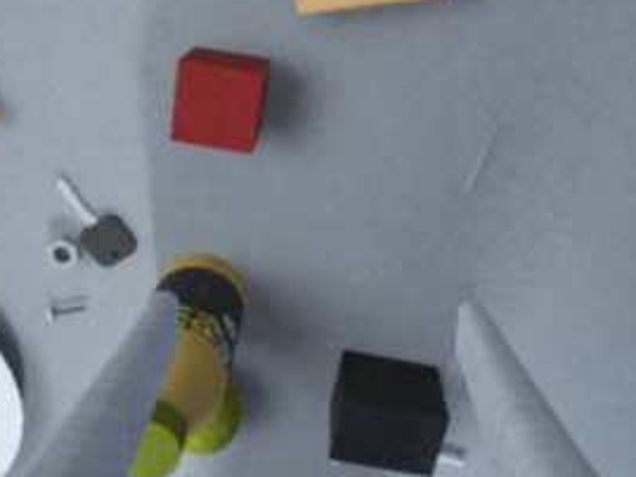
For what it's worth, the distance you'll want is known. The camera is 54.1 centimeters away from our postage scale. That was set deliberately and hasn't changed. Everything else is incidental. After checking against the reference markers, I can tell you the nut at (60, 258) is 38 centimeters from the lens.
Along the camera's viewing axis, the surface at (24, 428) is 44.1 centimeters out.
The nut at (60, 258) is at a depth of 38 centimeters.
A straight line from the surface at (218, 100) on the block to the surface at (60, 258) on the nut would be 15 centimeters long.
